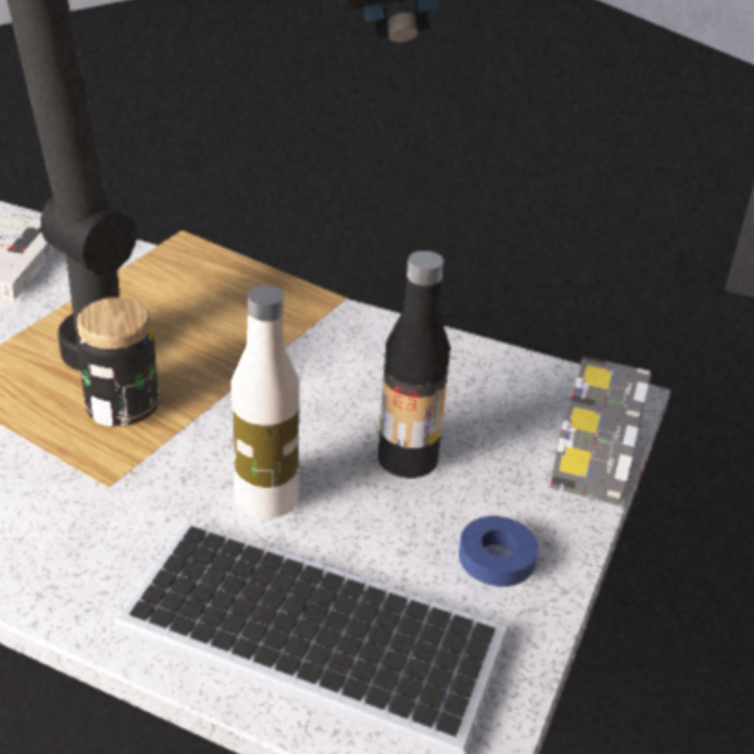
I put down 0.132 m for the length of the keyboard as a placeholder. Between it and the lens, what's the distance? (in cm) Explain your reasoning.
Real span ≈ 29.7 cm
Opposite edges: (148, 575), (485, 694)
Span in the image = sqrt((485 - 148)^2 + (694 - 575)^2) = 357 px
Focal length ≈ 1140 px
Depth = focal length * real span / span in the image = 1140 * 29.7 / 357 = 94.8 cm
